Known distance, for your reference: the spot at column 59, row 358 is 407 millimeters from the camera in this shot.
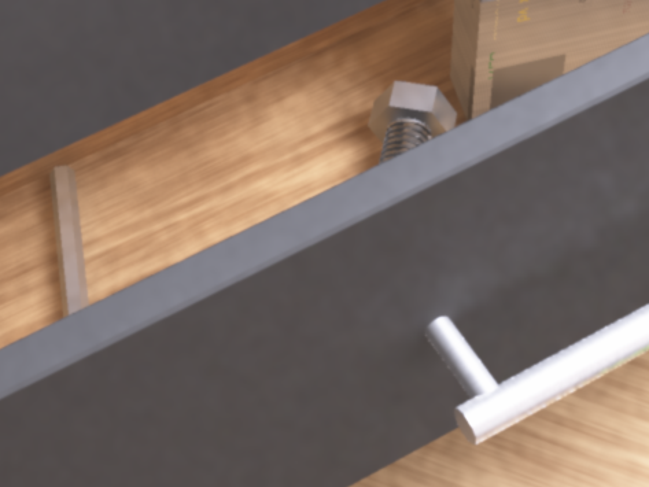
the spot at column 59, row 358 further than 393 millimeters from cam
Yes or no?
Yes.

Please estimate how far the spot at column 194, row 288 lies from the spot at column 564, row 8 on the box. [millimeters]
222

